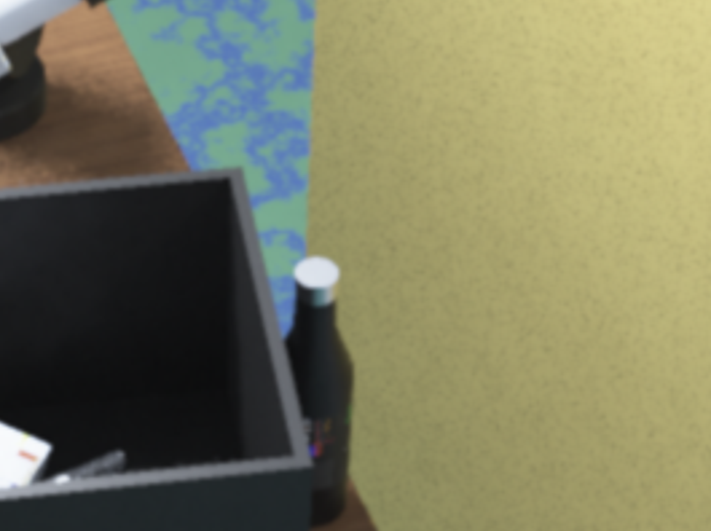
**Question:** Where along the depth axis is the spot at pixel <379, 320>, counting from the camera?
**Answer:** 3.16 metres

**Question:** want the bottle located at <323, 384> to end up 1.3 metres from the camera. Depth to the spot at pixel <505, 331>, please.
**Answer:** 2.78 metres

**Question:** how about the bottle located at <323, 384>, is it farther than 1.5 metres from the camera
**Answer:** yes

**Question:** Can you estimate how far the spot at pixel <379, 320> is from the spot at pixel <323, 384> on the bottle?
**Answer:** 1.14 metres

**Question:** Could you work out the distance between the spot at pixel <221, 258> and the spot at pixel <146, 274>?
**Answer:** 0.06 metres

